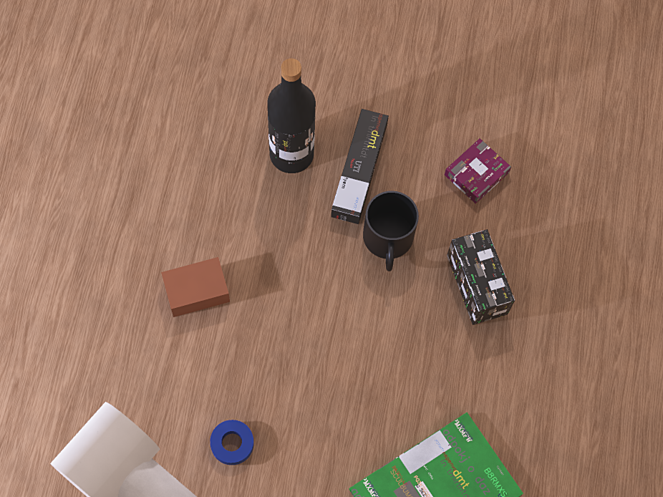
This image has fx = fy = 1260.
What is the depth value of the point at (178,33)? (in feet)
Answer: The point at (178,33) sits about 7.3 feet away.
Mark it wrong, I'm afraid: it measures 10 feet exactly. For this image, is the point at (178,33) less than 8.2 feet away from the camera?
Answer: No
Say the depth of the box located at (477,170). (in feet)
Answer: That's 9.5 feet.
